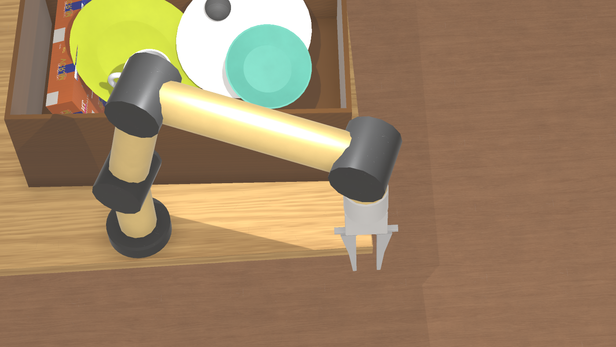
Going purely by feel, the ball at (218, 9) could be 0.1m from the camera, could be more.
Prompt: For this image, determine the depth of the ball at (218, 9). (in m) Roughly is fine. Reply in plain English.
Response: I'd estimate 2.3m.

